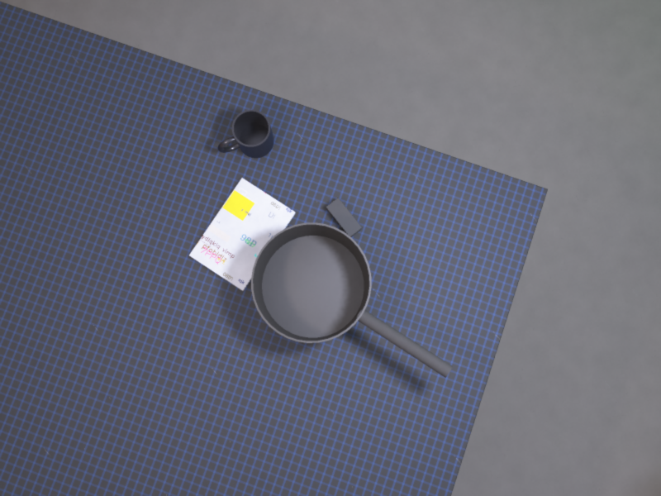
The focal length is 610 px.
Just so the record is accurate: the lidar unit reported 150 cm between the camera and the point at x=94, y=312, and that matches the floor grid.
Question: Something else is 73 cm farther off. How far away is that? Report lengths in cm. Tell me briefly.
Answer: That would be 223 cm.

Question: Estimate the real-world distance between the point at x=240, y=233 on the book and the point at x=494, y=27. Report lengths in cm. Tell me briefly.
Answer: 171.4 cm

